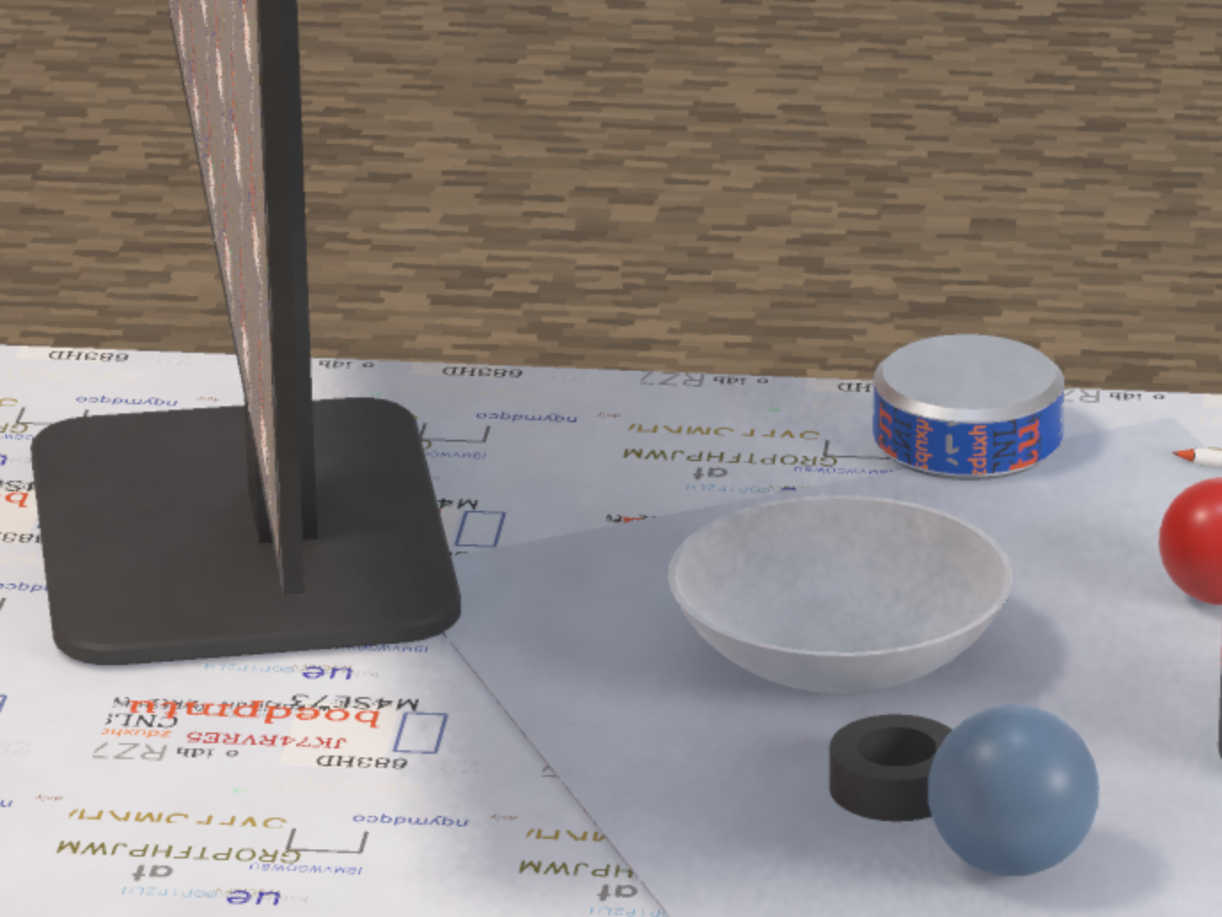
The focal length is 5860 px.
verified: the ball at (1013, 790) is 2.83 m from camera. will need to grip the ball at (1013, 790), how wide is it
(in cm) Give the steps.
Depth: about 283.0 cm (as stated)
Endpoints: (928, 790), (1098, 790)
Span in the image = 1098 - 928 = 170 px
Actual span = depth * span in the image / focal length = 283.0 * 170 / 5860 = 8.2 cm
